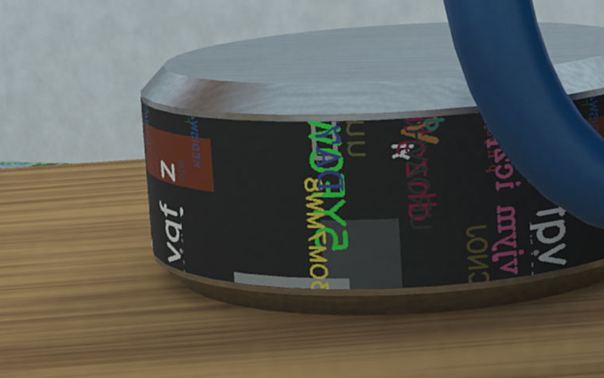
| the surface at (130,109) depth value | 4.576 meters. |
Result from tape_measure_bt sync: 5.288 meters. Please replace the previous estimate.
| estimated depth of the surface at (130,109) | 5.288 meters. |
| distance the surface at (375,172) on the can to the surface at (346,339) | 0.028 meters. |
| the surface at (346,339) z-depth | 0.328 meters. |
